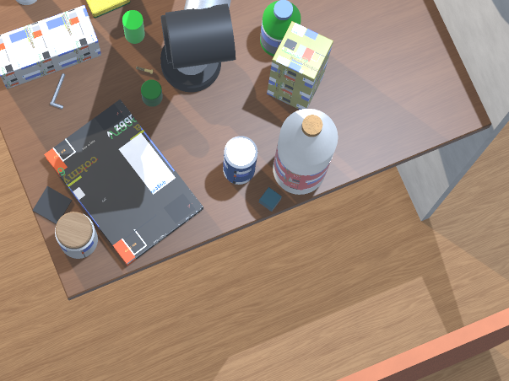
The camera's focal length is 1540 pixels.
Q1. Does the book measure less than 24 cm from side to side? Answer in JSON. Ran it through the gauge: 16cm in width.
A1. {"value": true}

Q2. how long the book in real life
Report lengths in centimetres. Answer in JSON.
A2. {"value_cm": 24}

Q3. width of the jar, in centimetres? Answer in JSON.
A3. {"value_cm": 6}

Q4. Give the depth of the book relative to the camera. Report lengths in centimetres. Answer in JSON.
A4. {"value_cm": 261}

